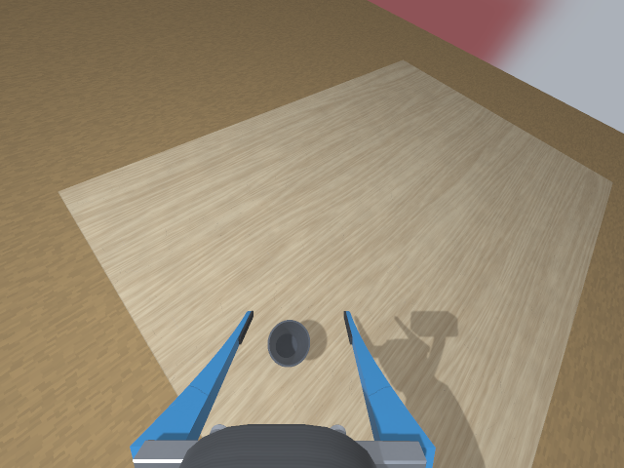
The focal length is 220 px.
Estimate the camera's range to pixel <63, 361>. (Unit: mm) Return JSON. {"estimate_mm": 885}
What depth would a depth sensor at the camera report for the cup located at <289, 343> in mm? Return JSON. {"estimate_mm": 454}
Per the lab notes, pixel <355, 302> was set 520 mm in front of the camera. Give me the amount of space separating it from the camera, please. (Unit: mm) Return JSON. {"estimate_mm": 520}
